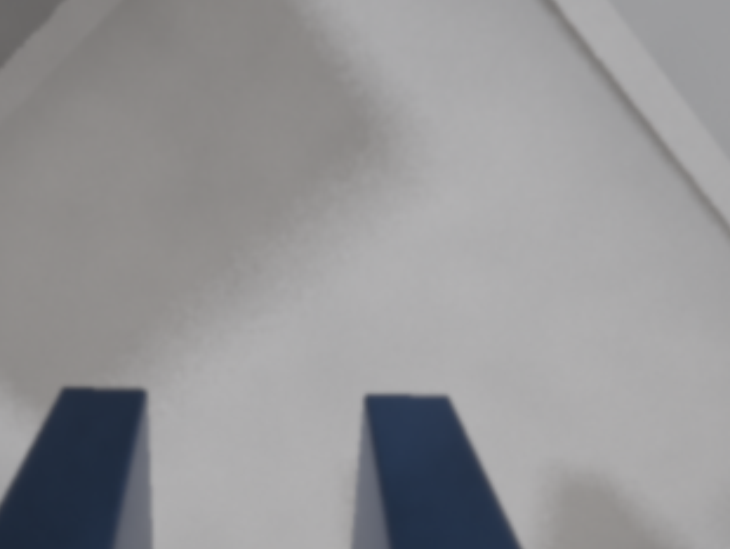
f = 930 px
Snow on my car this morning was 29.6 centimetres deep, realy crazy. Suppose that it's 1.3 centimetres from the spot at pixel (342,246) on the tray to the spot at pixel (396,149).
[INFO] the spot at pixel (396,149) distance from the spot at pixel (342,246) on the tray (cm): 1.3
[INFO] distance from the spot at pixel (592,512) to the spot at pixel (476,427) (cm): 2.2
